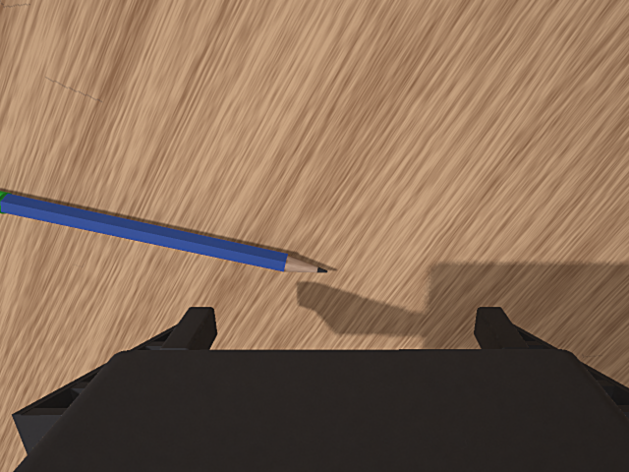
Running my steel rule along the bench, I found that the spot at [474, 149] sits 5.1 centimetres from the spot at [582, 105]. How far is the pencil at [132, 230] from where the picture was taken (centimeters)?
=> ~19.7 centimetres
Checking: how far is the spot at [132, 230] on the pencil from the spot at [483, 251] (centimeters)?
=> ~17.3 centimetres
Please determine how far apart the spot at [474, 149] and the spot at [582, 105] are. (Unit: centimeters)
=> 5.1 centimetres
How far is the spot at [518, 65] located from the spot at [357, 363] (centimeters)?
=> ~15.2 centimetres
